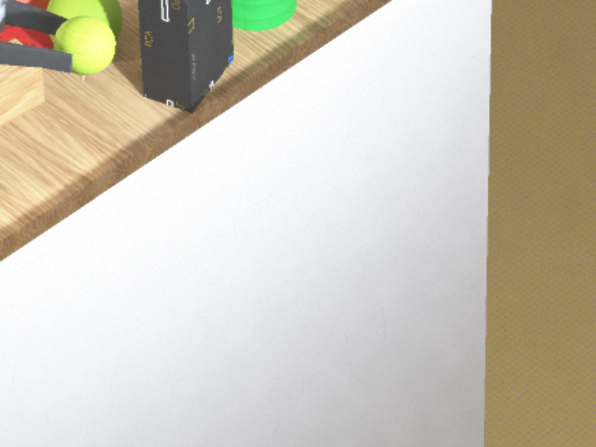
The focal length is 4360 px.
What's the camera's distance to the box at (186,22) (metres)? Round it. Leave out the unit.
4.6
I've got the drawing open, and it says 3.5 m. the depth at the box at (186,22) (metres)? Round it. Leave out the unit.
3.5
